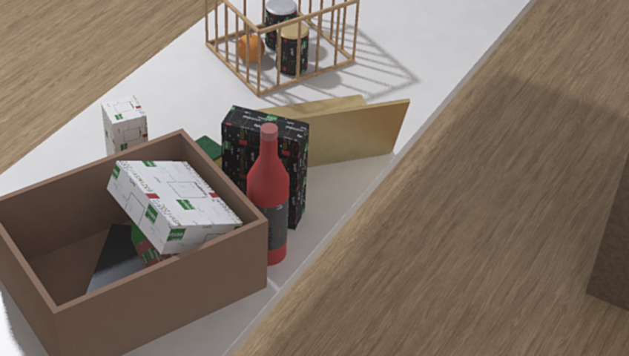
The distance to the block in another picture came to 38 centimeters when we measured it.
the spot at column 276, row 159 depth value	188 centimeters
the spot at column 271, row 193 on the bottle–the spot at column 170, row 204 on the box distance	18 centimeters
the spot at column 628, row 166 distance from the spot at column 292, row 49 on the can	91 centimeters
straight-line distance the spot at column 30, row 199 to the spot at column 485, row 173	180 centimeters
